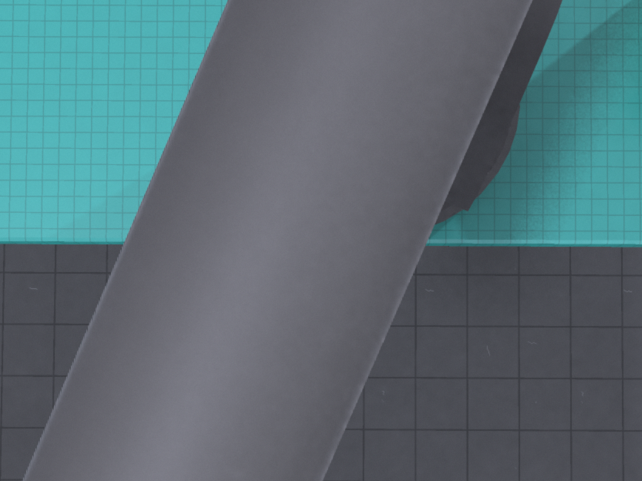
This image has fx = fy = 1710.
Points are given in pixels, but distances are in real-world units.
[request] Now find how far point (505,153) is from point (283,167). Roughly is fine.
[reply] approximately 46 cm
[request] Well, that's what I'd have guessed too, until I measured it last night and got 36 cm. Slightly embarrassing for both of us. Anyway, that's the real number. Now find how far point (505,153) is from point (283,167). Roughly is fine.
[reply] 36 cm
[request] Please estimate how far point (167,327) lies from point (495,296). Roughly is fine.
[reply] approximately 111 cm
